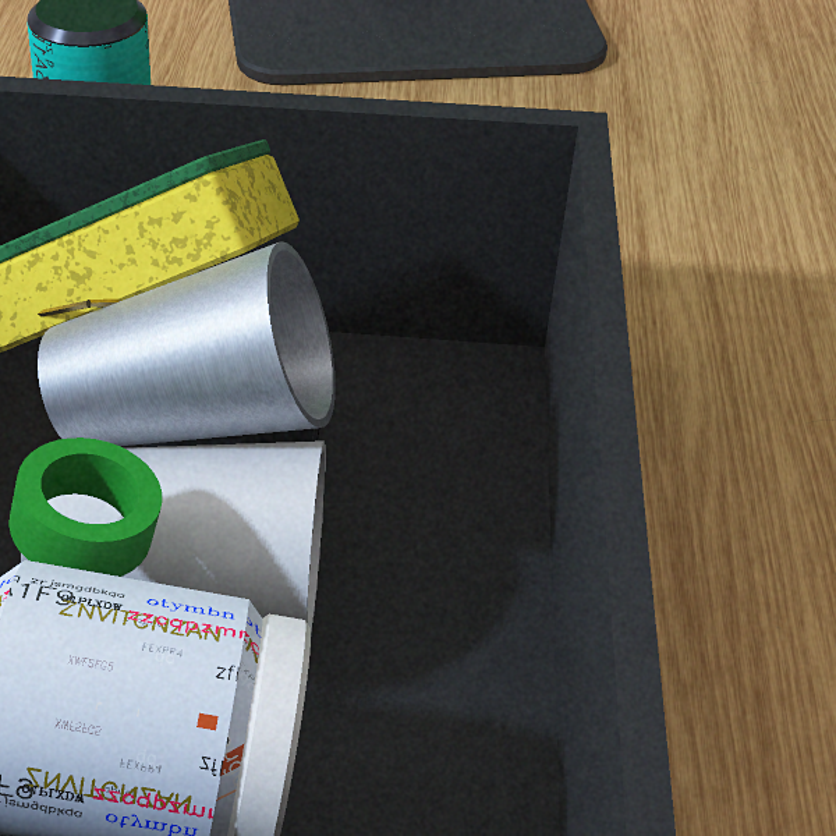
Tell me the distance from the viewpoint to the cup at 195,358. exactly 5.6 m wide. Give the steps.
5.6 m can't be right, so I'll go by the picture.
True size ≈ 5.6 cm
Edge pixels: (158, 288), (213, 437)
Size in the image = √((213 - 158)² + (437 - 288)²) = 159 px
Focal length ≈ 1580 px
Distance = focal length × true size / size in the image = 1580 × 5.6 / 159 = 55.6 cm
